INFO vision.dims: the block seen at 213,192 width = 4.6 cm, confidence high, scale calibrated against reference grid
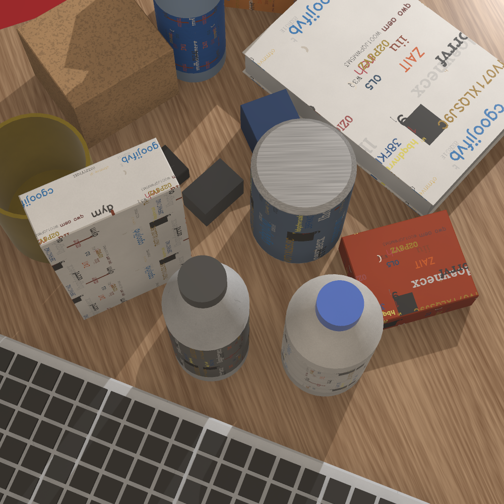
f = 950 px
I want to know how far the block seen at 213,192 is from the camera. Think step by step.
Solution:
Actual size ≈ 4.6 cm (from the question)
Edges: (191, 211), (235, 172)
Size in the image = √((235 - 191)² + (211 - 172)²) = 59 px
Distance from the camera = focal length · actual size / size in the image = 950 · 4.6 / 59 = 74.1 cm
